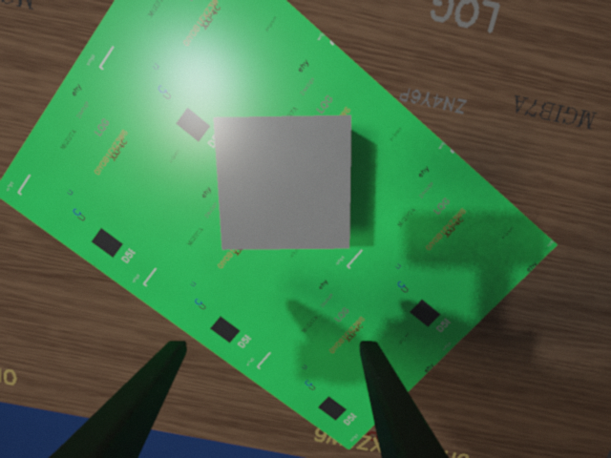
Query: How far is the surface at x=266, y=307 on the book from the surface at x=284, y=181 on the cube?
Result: 9.2 centimetres
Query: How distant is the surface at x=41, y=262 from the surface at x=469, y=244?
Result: 26.3 centimetres
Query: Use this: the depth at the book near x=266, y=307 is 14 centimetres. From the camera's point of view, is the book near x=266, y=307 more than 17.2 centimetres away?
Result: no
